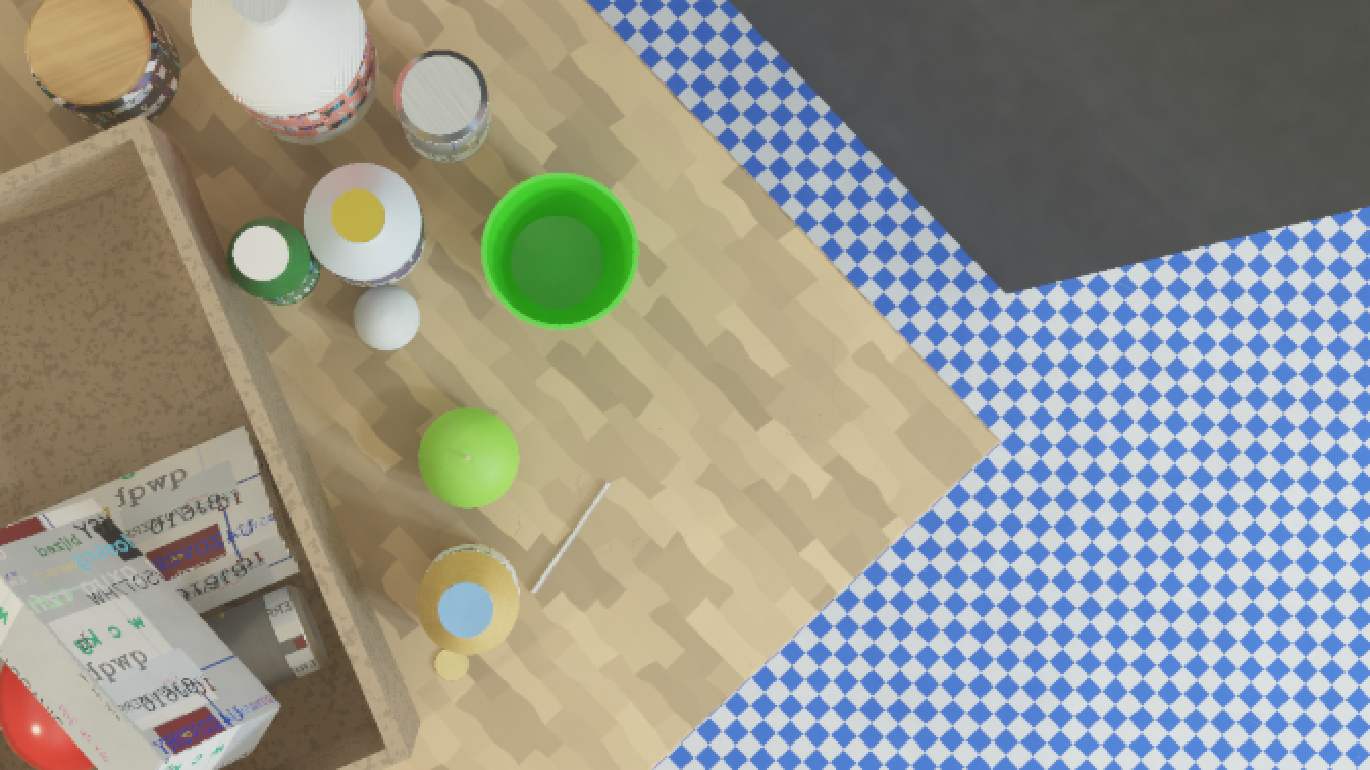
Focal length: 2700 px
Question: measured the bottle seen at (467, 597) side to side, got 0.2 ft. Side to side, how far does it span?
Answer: 0.2 ft.

